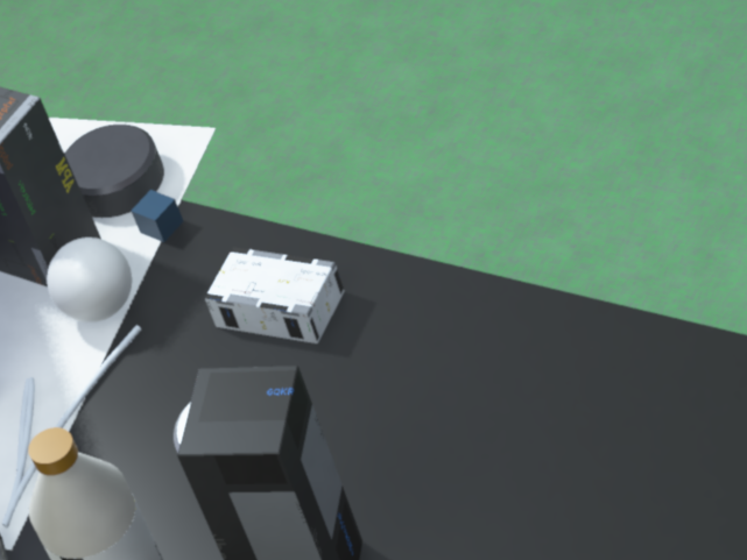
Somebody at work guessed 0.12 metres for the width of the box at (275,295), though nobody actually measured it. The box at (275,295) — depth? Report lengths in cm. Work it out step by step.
Actual size: about 6.3 cm
Edges: (267, 335), (280, 255)
Apparent size = sqrt((280 - 267)^2 + (335 - 255)^2) = 81 px
Focal length: about 2290 px
Depth = focal length * actual size / apparent size = 2290 * 6.3 / 81 = 178.1 cm
